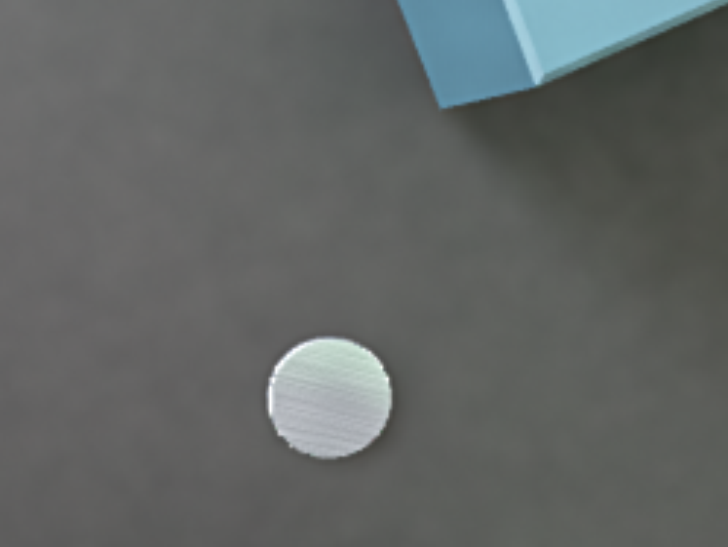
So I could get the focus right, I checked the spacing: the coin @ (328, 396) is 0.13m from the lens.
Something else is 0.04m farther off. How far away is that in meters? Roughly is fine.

0.17m

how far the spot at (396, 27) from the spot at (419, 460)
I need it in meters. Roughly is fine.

around 0.06m

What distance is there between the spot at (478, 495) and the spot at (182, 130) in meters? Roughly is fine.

around 0.06m

